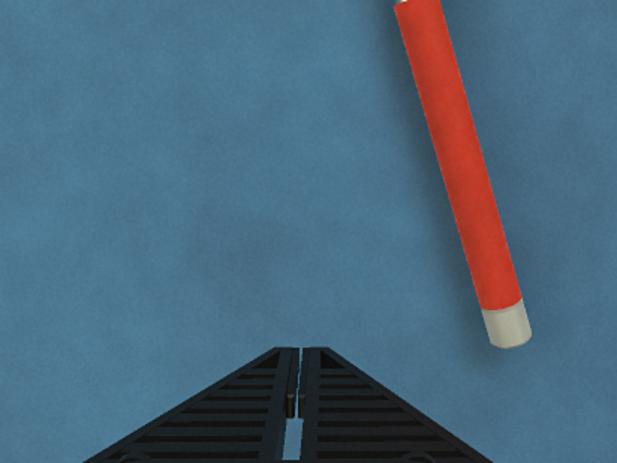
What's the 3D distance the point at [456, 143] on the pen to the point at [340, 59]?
3.6 centimeters.
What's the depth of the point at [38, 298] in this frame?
18 centimeters.
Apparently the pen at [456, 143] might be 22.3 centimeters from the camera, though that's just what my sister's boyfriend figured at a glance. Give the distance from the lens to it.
15 centimeters.
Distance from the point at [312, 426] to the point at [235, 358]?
7.6 centimeters.
